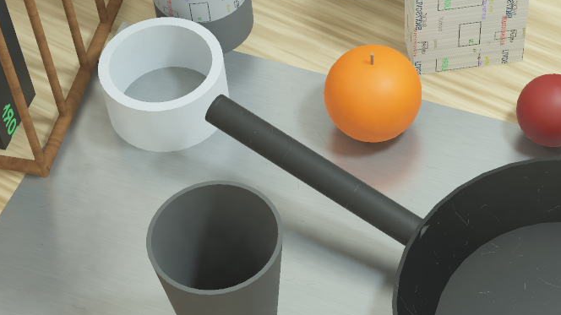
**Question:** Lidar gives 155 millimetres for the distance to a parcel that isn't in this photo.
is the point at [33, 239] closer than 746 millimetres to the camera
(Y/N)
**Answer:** N

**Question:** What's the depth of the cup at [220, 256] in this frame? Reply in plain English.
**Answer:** The camera sees the cup at [220, 256] at a depth of 884 millimetres.

